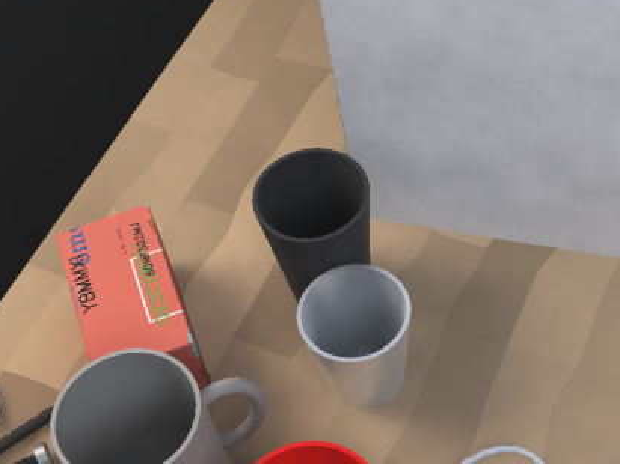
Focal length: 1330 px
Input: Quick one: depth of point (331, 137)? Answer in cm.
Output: About 104.5 cm.
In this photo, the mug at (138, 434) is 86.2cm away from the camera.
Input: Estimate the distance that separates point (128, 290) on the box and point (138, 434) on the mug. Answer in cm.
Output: Straight line: 9.4 cm.
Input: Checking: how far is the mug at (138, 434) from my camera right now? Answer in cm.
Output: It's 86.2 cm, as stated.
